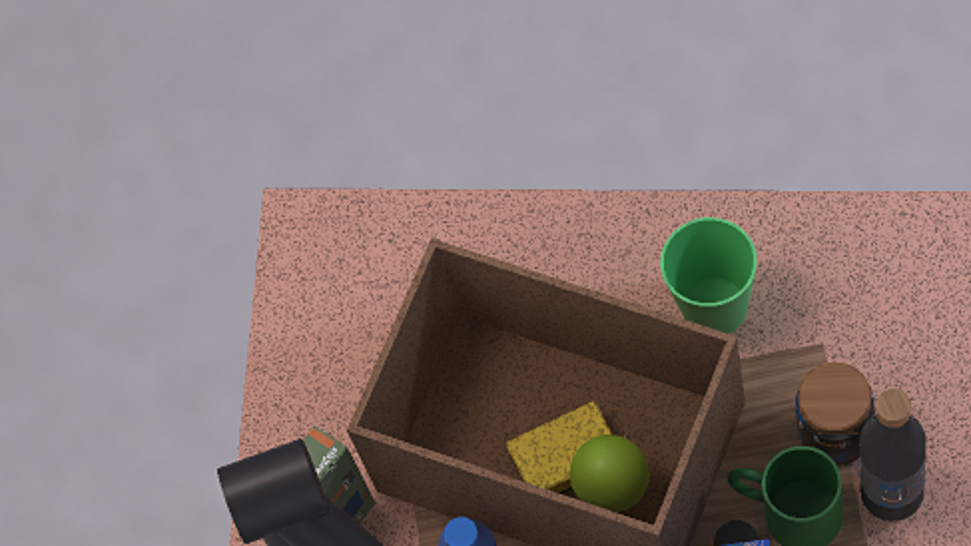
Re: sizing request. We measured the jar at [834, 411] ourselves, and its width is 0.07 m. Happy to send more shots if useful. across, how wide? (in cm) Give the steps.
Physical size = 7.0 cm (as stated)
So the width is 7.0 cm.
